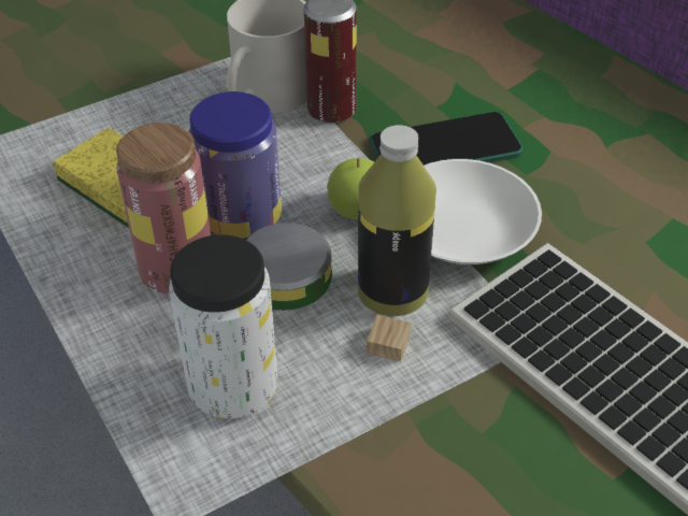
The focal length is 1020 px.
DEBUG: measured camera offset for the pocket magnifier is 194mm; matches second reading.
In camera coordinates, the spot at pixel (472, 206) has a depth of 1009mm.
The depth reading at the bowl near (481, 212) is 1003mm.
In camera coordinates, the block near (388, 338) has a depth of 875mm.
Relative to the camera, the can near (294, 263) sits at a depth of 913mm.
